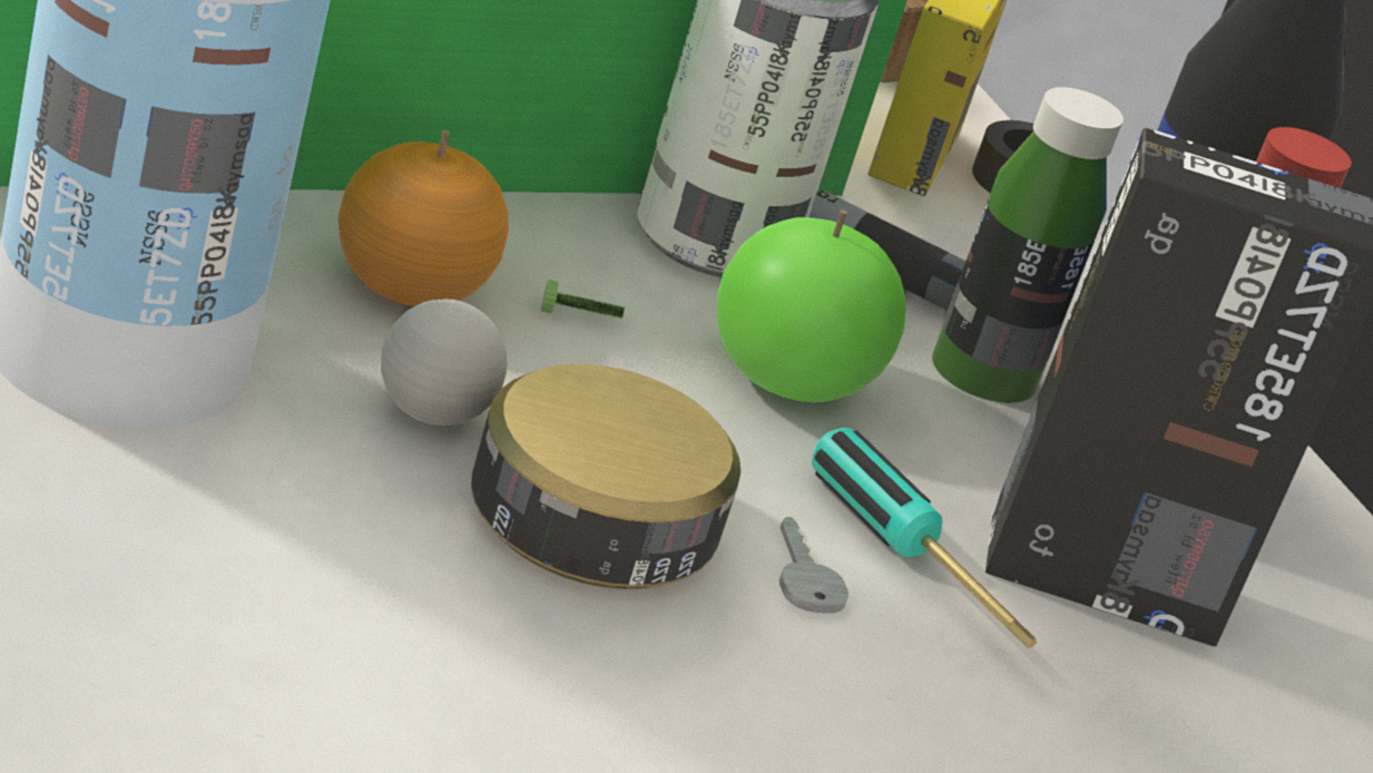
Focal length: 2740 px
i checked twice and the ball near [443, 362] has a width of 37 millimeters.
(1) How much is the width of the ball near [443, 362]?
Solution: 37 millimeters
